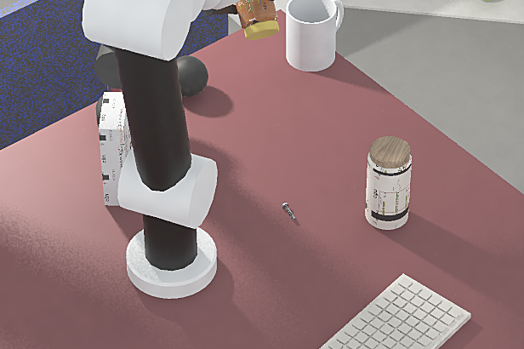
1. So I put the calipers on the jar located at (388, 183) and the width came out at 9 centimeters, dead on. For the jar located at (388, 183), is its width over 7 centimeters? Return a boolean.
True
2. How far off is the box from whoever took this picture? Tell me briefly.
Depth: 411 centimeters.
